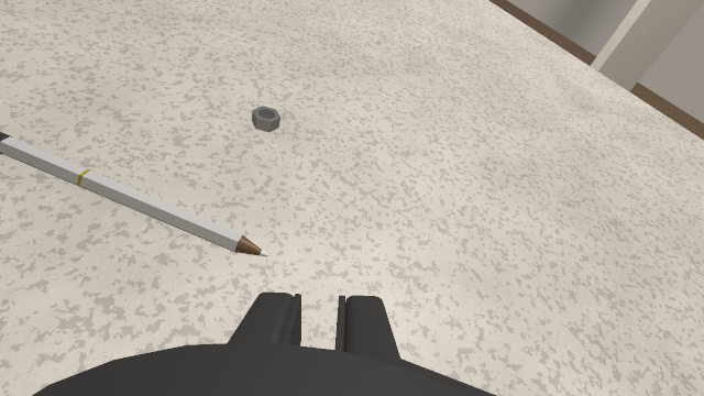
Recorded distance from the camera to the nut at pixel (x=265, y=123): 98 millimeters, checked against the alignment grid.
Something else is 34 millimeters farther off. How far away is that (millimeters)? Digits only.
132
